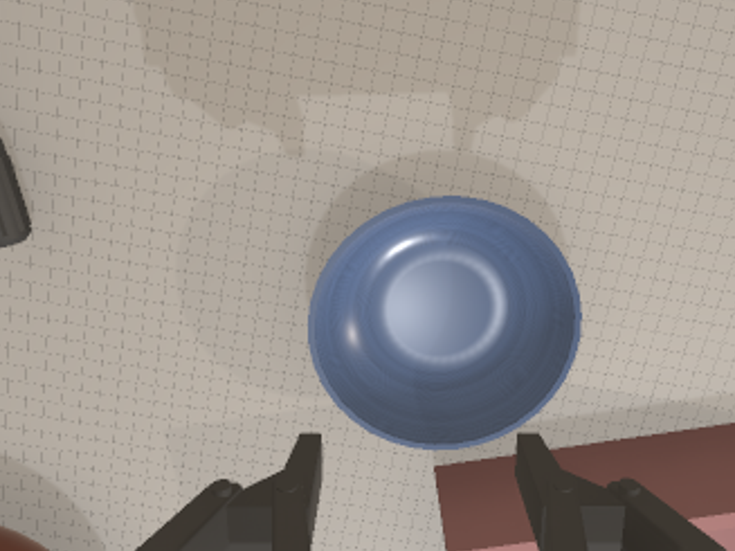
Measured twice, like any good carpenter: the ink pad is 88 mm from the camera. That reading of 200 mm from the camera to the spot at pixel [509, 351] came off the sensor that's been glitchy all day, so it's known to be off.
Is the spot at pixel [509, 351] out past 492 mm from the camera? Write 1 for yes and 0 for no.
0
